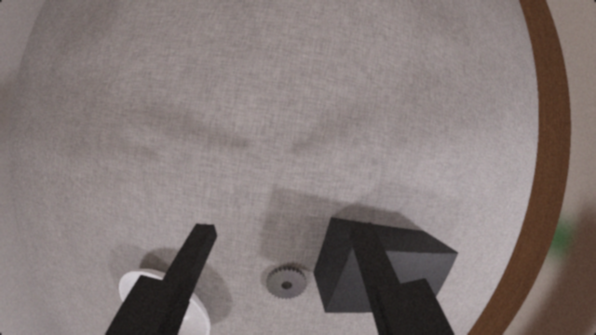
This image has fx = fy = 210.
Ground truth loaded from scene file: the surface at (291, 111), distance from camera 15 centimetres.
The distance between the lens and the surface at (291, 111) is 15 centimetres.
